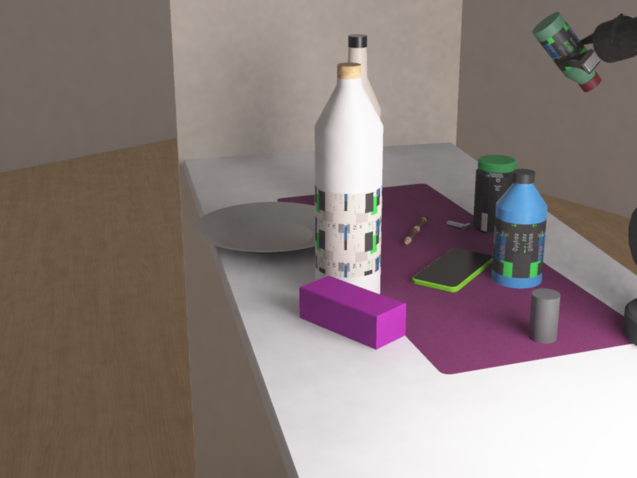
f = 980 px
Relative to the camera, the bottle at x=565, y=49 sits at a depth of 1.355 meters.
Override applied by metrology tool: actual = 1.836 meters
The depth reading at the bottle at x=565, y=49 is 1.836 meters.
